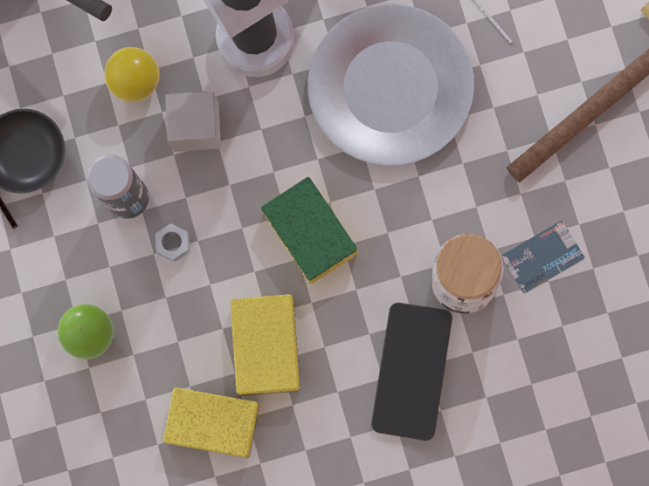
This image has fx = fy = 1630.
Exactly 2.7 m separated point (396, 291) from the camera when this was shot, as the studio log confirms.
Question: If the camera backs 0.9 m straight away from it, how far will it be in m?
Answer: 3.6 m

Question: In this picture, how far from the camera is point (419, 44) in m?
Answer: 2.76 m

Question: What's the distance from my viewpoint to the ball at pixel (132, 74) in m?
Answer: 2.69 m

